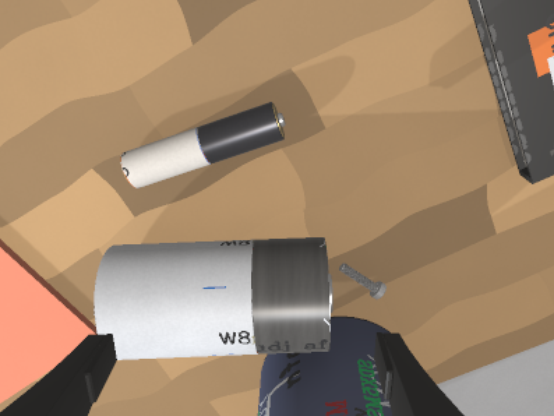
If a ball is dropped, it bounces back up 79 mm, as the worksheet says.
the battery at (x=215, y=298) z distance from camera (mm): 127
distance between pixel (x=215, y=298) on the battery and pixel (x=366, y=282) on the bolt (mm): 52
